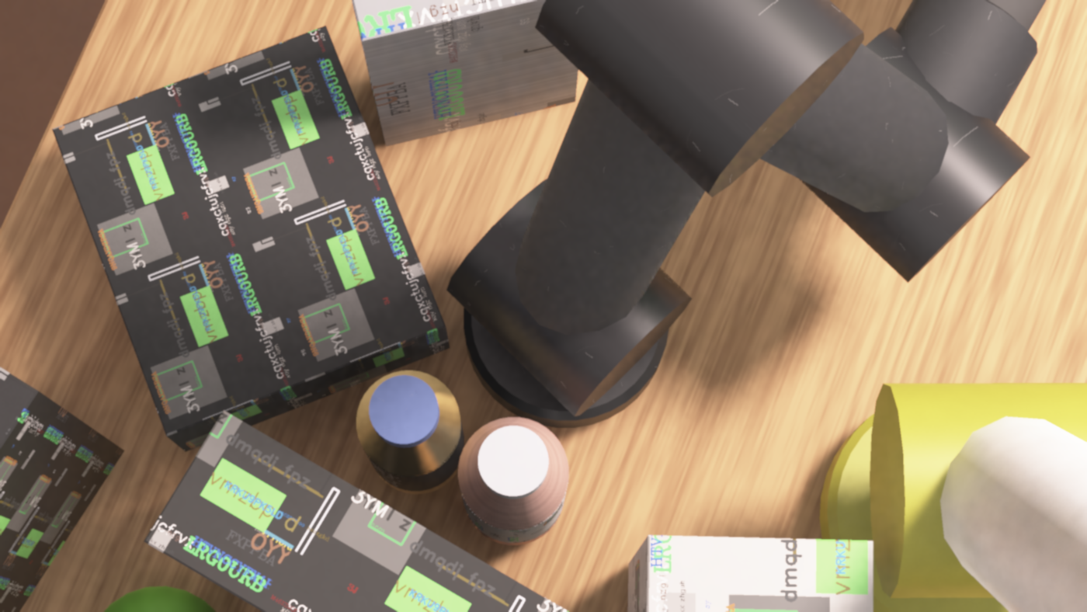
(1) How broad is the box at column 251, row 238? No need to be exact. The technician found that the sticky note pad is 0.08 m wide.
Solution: 0.14 m.
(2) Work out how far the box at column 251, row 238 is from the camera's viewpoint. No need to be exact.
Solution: 1.04 m.
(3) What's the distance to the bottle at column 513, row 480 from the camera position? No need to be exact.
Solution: 0.94 m.
